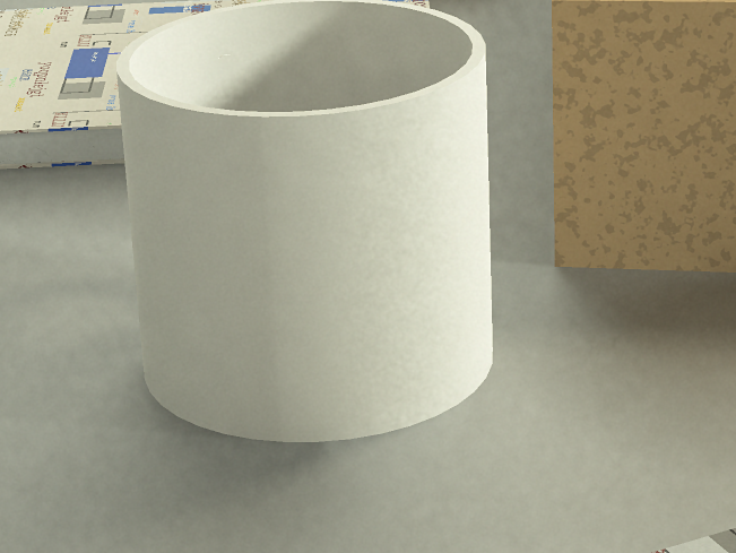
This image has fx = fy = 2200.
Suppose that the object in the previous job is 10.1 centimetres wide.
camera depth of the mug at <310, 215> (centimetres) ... 48.9
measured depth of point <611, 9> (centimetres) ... 56.4
